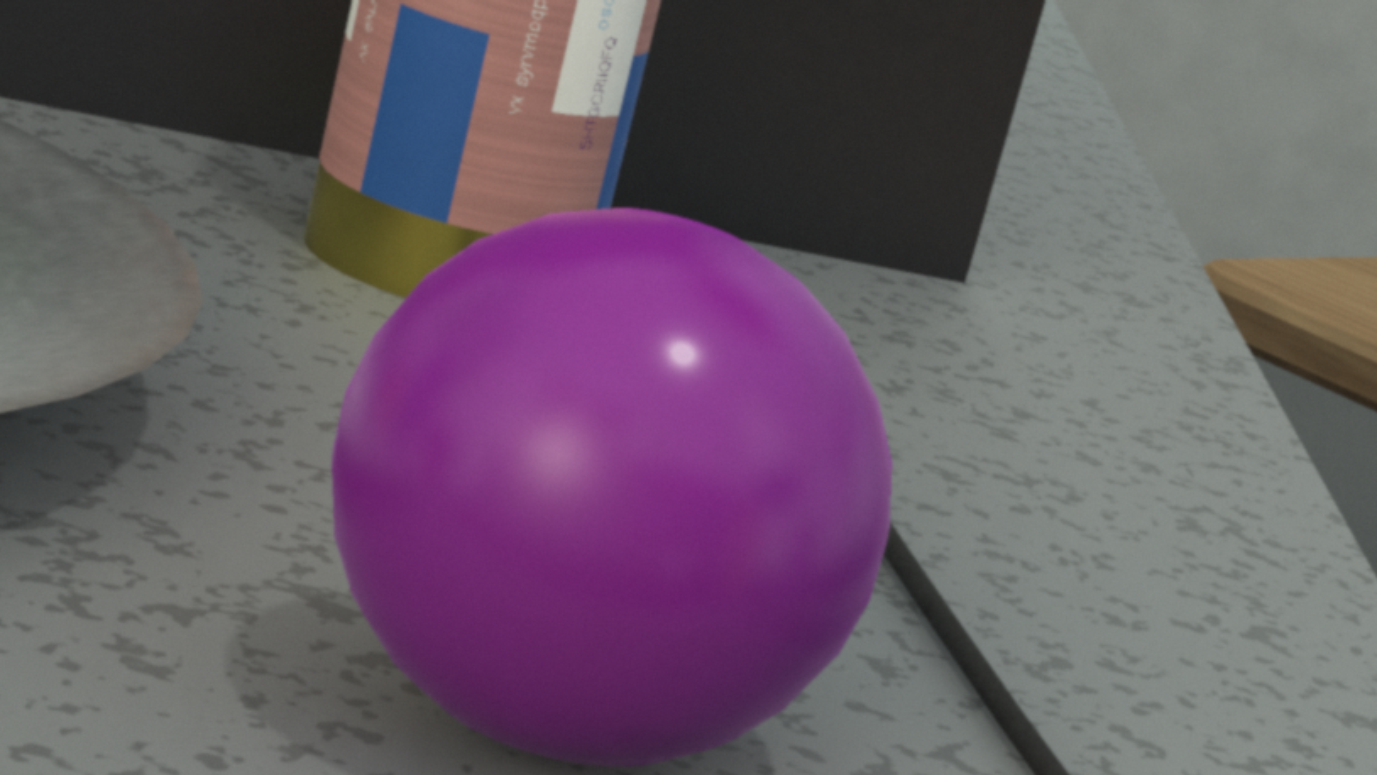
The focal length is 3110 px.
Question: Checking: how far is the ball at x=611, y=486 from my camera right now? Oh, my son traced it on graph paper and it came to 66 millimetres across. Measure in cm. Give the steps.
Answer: True span = 6.6 cm (given)
Endpoints: (334, 487), (890, 487)
Span in pixels = 890 - 334 = 556 px
Distance from the camera = focal length * true span / span in pixels = 3110 * 6.6 / 556 = 36.9 cm
